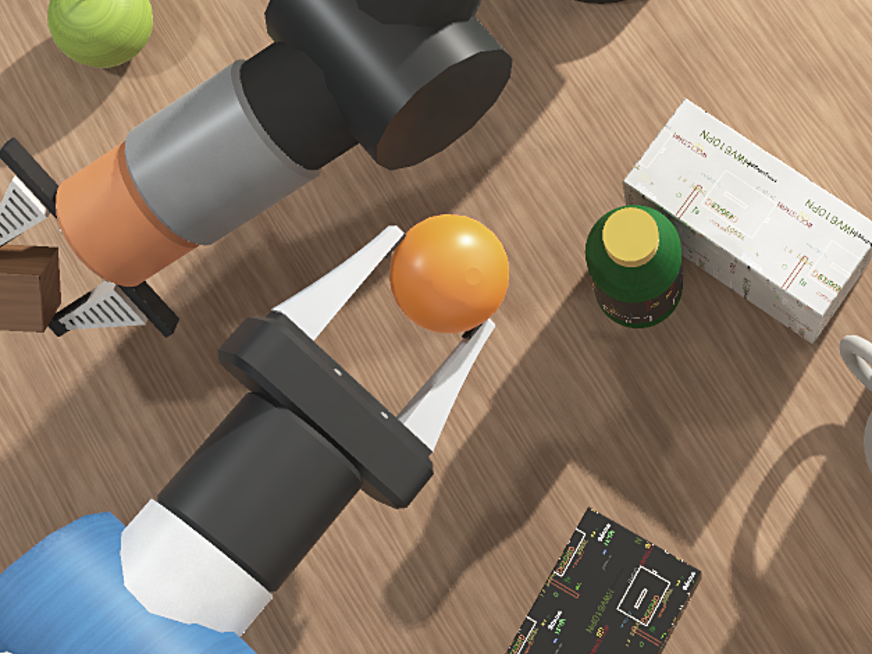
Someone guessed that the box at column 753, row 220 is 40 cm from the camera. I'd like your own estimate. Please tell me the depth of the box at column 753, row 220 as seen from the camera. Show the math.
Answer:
Real size ≈ 14.0 cm
Edges: (647, 150), (851, 288)
Size in pixels = sqrt((851 - 647)^2 + (288 - 150)^2) = 246 px
Focal length ≈ 1540 px
Distance from the camera = focal length * real size / size in pixels = 1540 * 14.0 / 246 = 87.6 cm
